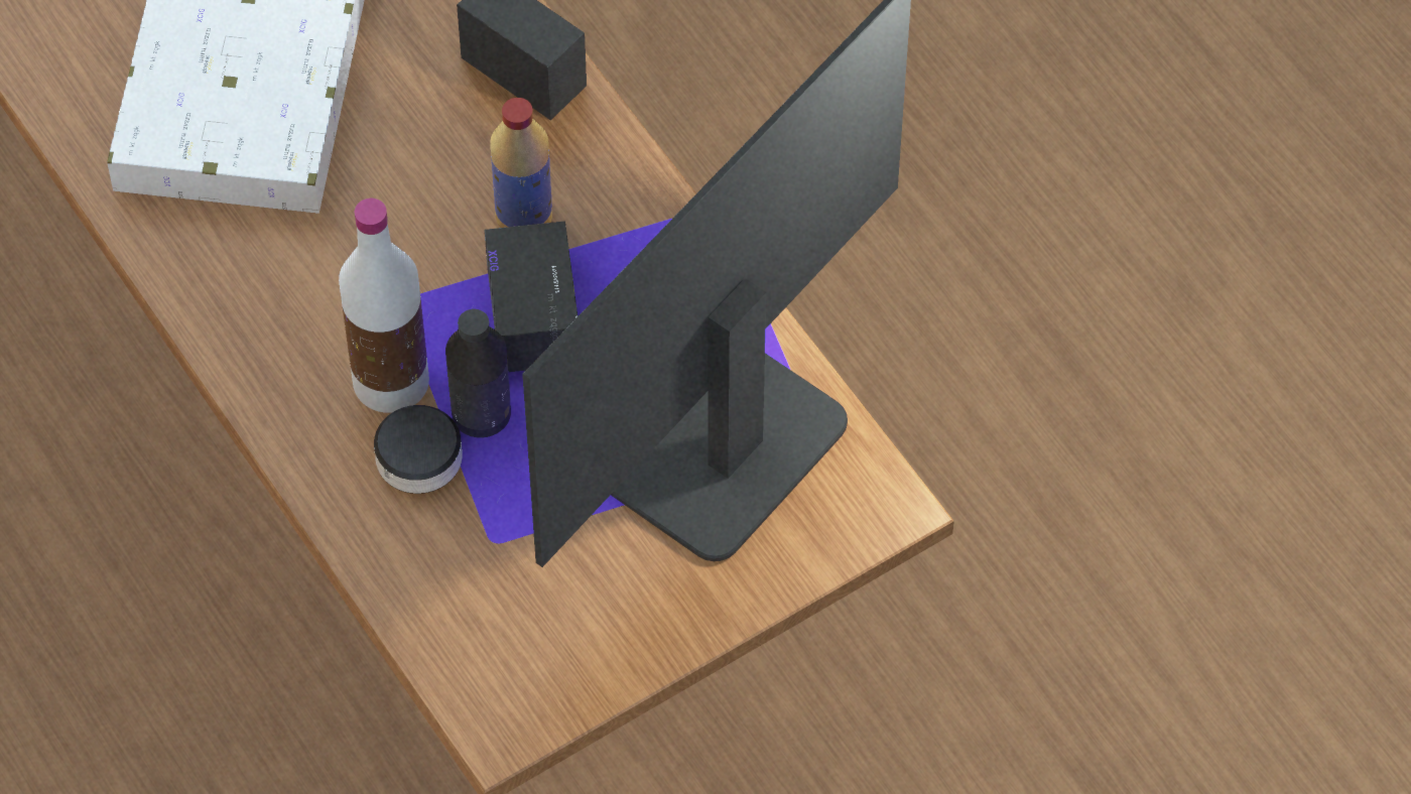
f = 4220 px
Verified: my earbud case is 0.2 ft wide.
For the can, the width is 0.3 ft.
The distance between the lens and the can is 13.5 ft.
